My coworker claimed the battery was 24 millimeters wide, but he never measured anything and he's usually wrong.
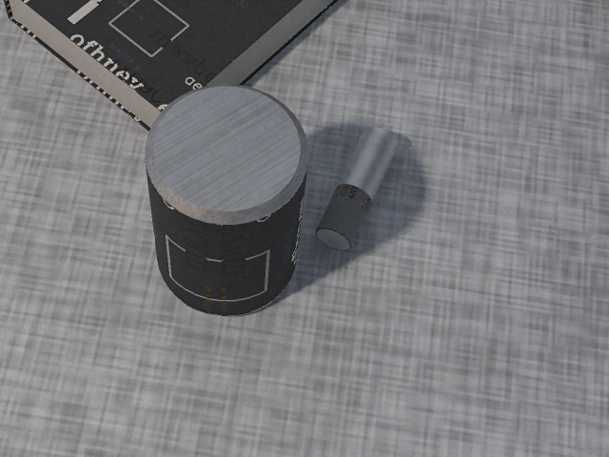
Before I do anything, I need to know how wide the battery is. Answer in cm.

2 cm.

